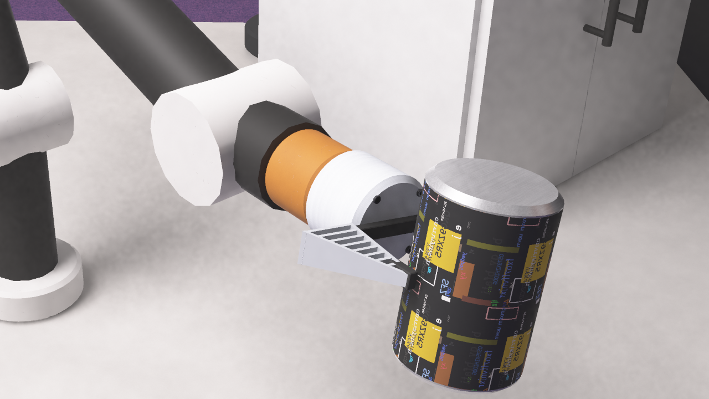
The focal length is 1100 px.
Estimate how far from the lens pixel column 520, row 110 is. 1.176 m
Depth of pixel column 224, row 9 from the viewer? 3.598 m
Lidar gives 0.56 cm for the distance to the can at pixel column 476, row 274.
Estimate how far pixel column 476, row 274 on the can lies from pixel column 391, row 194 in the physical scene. 0.095 m
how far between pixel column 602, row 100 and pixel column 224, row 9 2.461 m
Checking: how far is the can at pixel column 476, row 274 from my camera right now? 0.56 cm can't be right. It looks like about 0.555 m.
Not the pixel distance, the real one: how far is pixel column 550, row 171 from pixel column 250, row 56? 0.51 m
